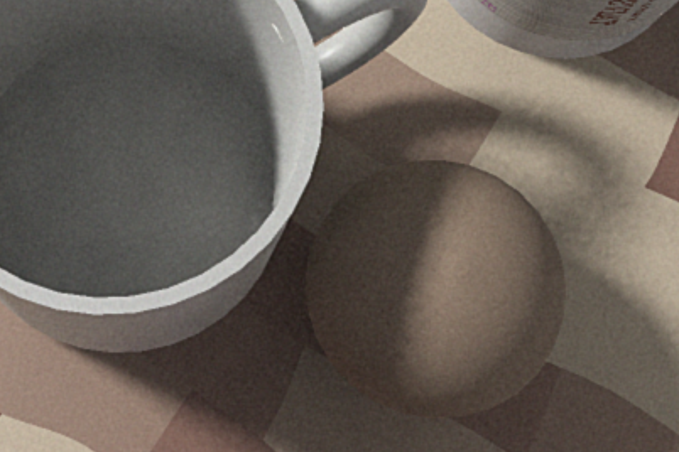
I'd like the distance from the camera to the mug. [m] 0.328 meters
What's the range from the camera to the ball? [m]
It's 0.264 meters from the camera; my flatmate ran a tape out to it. 0.264 meters
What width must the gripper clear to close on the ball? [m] 0.054 meters
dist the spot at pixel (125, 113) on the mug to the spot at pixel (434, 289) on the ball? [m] 0.097 meters
